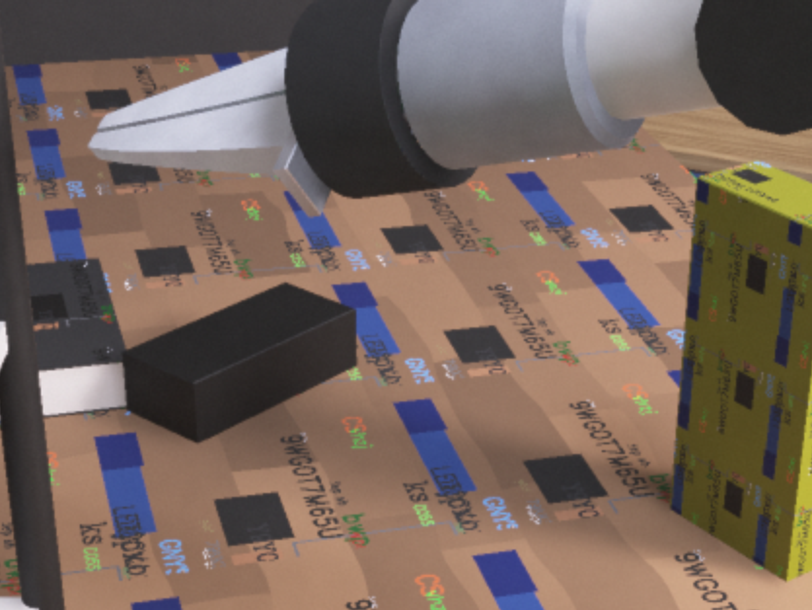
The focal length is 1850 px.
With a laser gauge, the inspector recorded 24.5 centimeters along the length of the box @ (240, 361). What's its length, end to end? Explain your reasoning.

Actual size ~ 24.5 cm (as stated)
Answer: 24.5 cm
